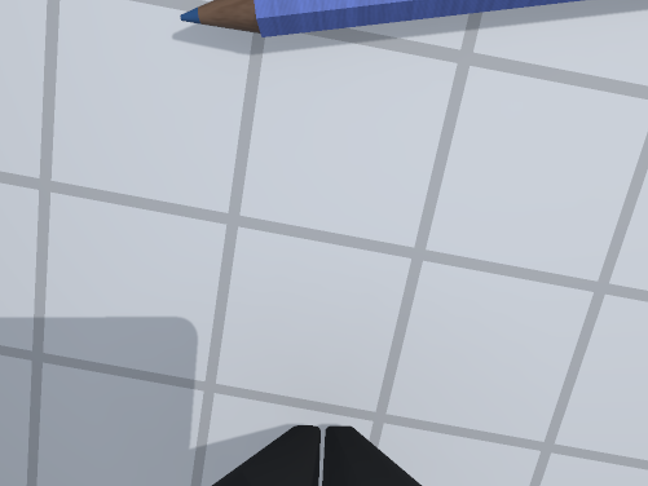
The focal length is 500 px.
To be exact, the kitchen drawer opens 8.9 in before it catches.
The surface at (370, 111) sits 3.5 in from the camera.
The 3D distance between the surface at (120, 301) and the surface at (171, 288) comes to 0.4 in.
